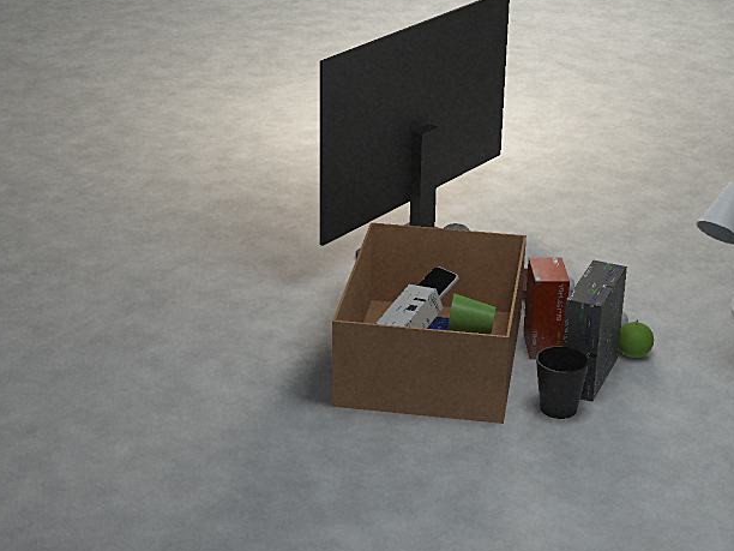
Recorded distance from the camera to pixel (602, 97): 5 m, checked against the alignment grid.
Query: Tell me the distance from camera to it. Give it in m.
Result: 5 m
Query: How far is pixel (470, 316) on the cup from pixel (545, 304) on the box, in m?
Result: About 0.19 m
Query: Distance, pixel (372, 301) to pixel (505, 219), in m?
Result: About 0.62 m
